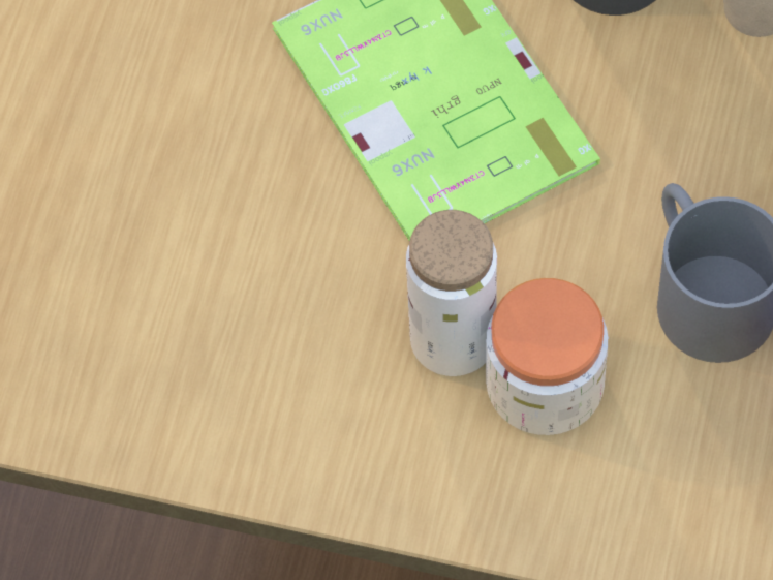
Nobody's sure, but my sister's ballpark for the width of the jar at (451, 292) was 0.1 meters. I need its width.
0.06 meters
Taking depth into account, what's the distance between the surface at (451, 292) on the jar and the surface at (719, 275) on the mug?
0.25 meters
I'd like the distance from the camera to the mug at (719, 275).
2.22 meters
